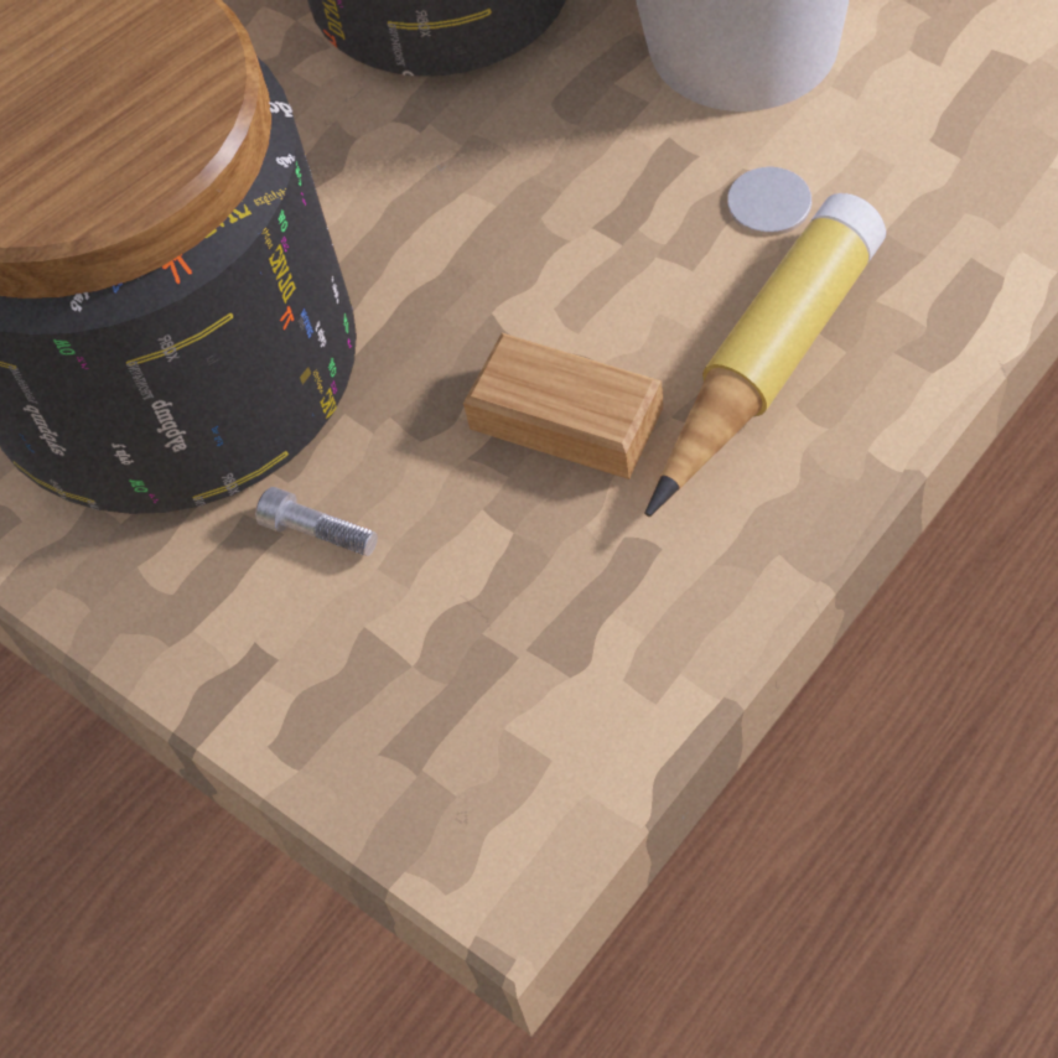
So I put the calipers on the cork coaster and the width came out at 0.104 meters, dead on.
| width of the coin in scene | 0.021 meters |
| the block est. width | 0.024 meters |
